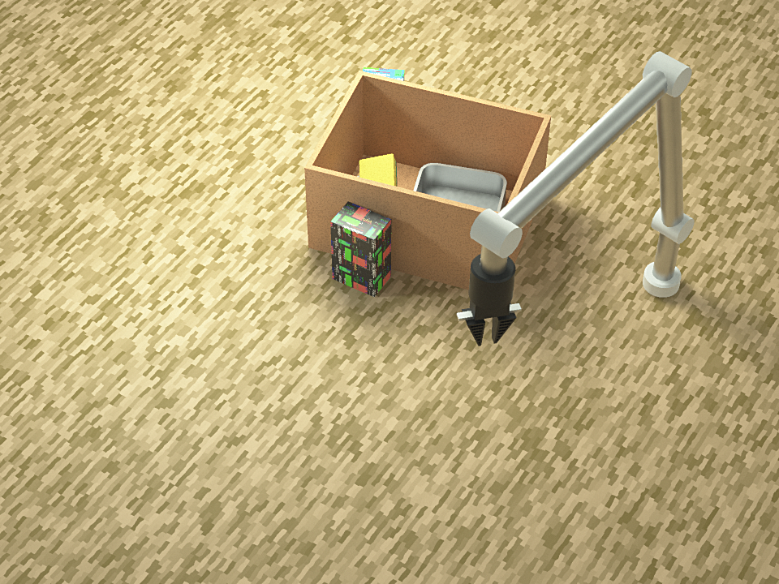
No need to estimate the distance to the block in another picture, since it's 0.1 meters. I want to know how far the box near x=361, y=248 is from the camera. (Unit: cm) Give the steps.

Real size ≈ 11.4 cm
Endpoints: (331, 249), (390, 249)
Apparent size = 390 - 331 = 59 px
Focal length ≈ 1580 px
Depth = focal length · real size / apparent size = 1580 · 11.4 / 59 = 305.3 cm
